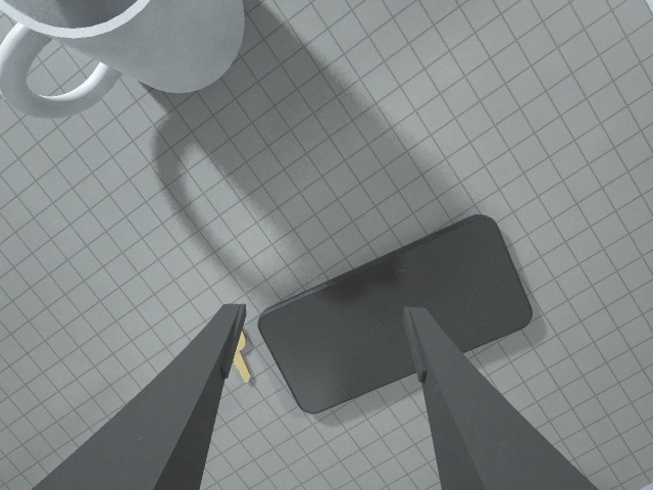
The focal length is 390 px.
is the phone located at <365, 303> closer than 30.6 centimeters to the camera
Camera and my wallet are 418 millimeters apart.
Yes.
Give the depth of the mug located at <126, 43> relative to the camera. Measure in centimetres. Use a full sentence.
Seen from the camera, the mug located at <126, 43> lies at a depth of 14 centimeters.
